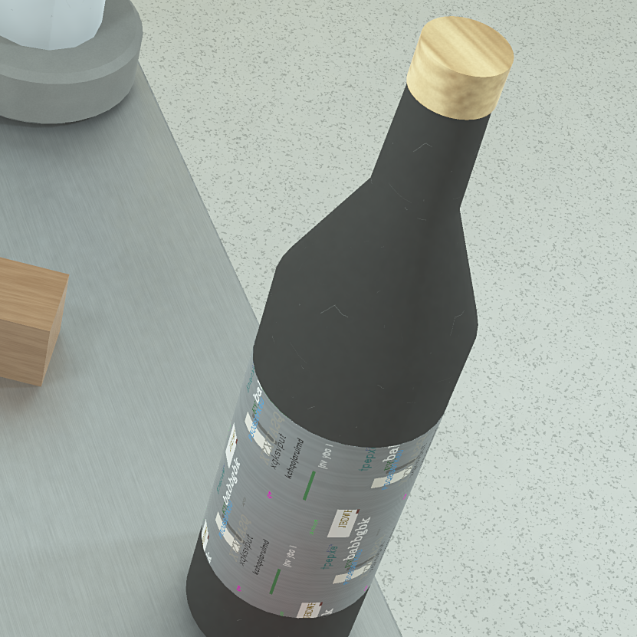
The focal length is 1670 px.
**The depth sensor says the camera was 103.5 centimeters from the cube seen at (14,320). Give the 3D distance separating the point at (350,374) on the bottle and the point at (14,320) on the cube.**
About 32.3 centimeters.

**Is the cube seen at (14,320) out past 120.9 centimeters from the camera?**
No.

